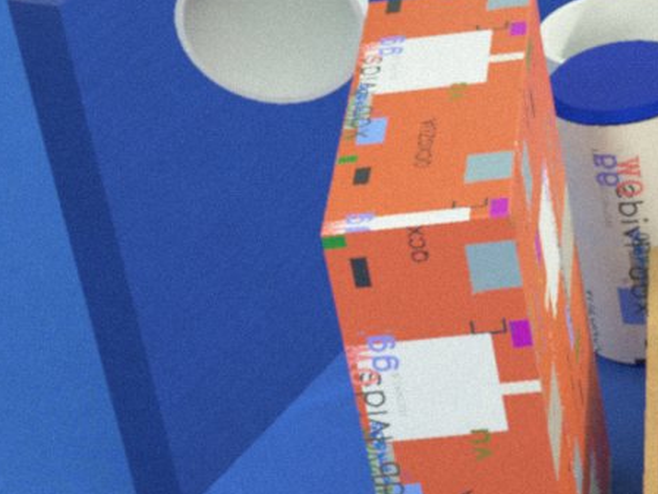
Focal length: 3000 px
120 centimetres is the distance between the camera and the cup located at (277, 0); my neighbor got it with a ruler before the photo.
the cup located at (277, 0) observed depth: 120 centimetres.
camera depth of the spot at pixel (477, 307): 94.1 centimetres.
